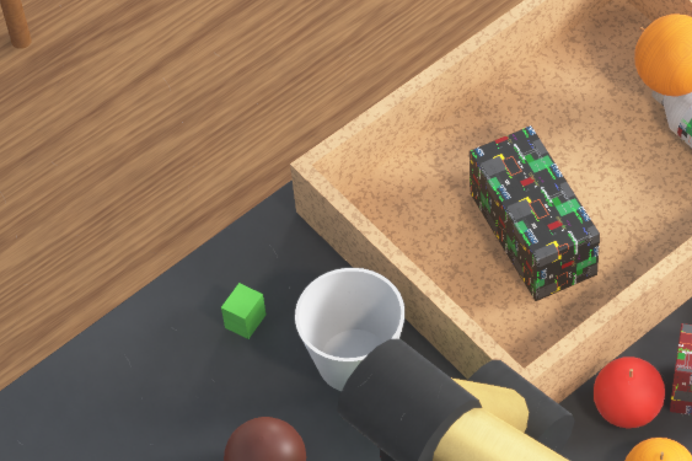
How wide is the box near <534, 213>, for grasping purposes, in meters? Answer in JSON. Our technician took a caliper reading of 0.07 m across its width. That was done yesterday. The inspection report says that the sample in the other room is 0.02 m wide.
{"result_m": 0.07}
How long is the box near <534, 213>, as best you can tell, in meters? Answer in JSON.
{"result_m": 0.13}
